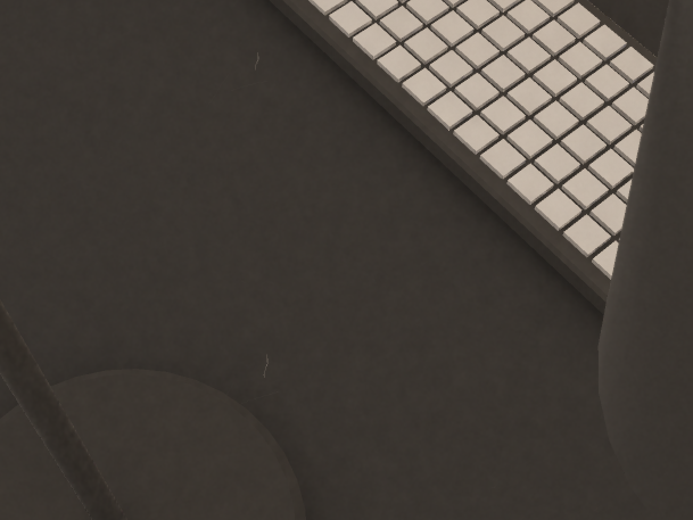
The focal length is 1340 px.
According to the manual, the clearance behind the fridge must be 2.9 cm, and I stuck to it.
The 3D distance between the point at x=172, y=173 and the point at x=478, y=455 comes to 20.5 cm.
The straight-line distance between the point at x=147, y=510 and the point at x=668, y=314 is 37.4 cm.
